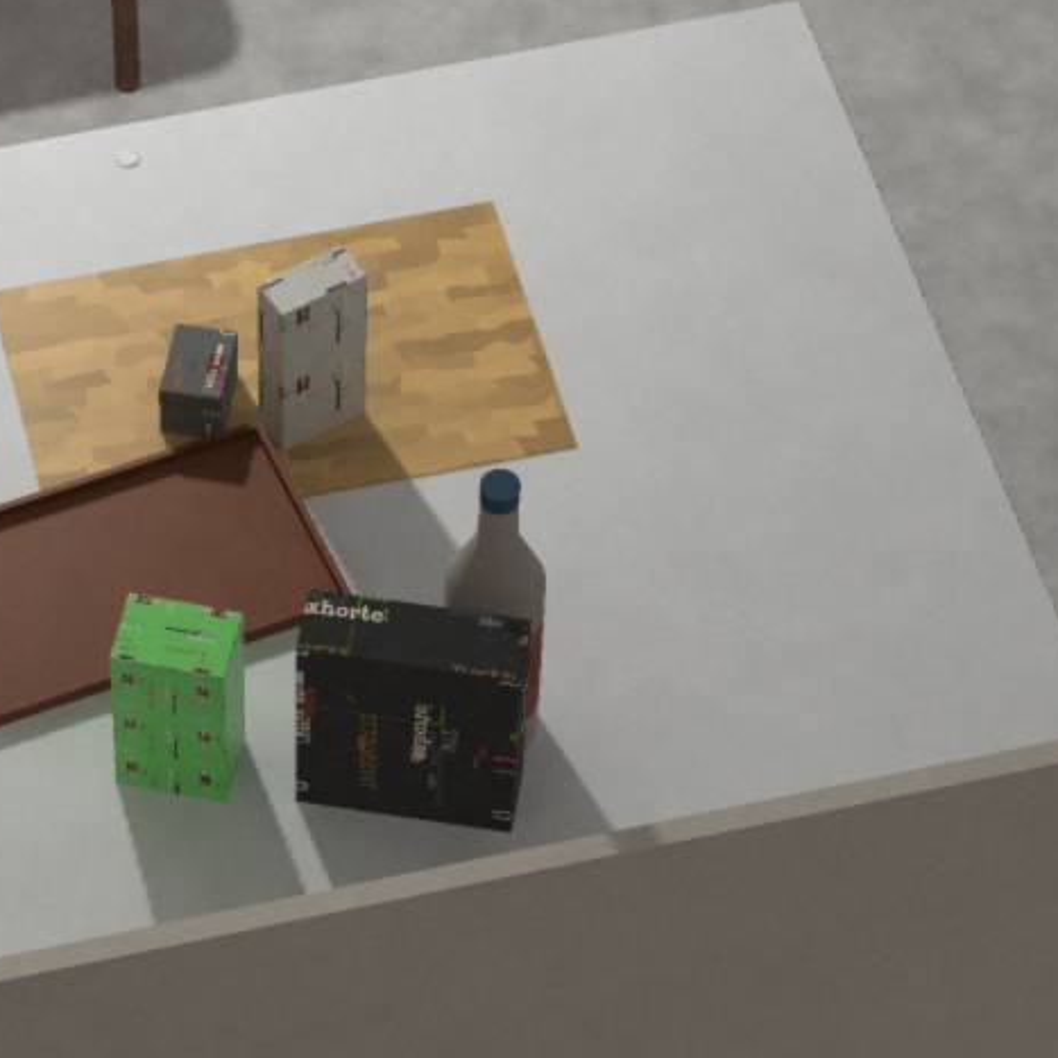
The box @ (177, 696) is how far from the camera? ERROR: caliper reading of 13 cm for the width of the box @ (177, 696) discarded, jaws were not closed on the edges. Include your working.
Physical size ≈ 9.9 cm
Endpoints: (112, 697), (243, 697)
Apparent size = 243 - 112 = 131 px
Focal length ≈ 5040 px
Distance = focal length * physical size / apparent size = 5040 * 9.9 / 131 = 380.9 cm
